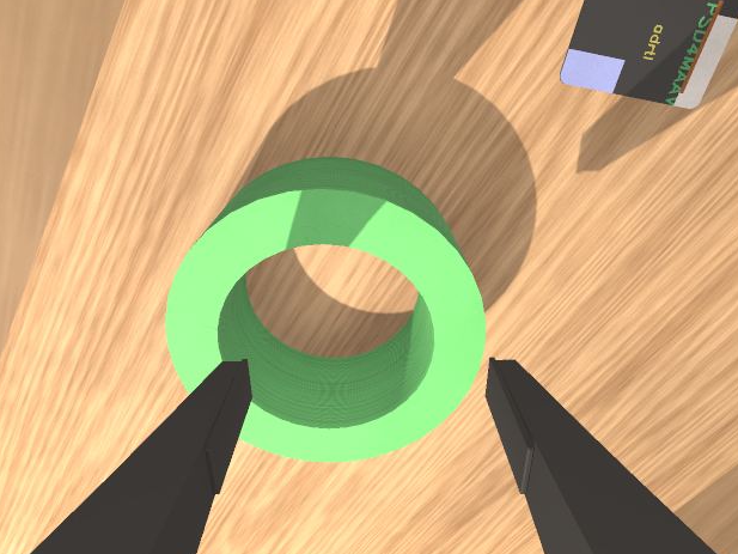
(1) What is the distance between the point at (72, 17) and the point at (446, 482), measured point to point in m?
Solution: 0.268
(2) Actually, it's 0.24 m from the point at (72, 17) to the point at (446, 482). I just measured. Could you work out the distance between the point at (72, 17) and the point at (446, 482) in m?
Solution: 0.24
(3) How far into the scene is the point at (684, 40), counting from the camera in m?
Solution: 0.158
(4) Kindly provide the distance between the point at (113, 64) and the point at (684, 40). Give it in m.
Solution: 0.181
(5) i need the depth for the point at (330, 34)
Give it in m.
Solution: 0.155
